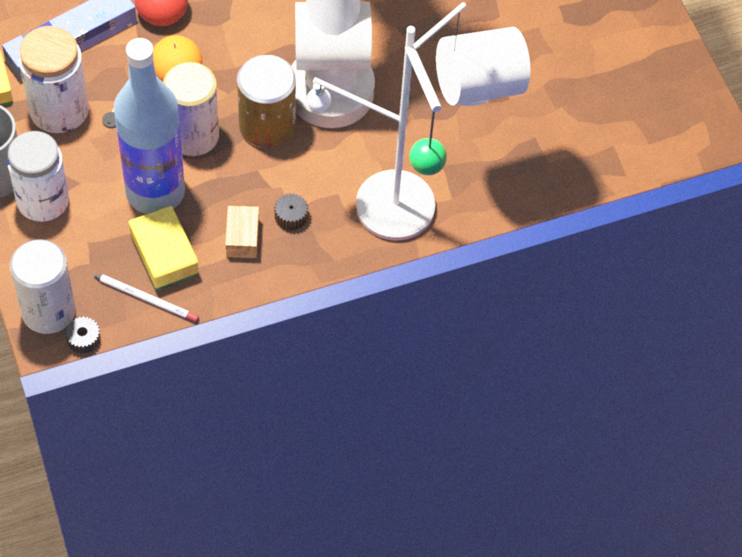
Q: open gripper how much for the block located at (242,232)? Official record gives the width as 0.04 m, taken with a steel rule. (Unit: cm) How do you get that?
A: Real span = 4.0 cm, as given
No estimate is needed, so the answer is 4.0 cm.
